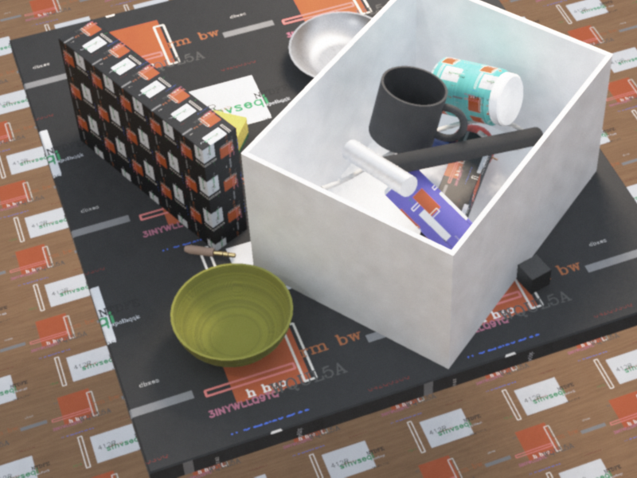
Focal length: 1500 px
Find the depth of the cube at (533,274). 1.9 meters
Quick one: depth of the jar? 2 meters
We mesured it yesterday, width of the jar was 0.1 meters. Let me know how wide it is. 0.1 meters
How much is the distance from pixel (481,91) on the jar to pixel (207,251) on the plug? 0.4 meters
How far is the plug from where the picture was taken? 1.9 meters
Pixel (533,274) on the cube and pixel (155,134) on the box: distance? 0.5 meters
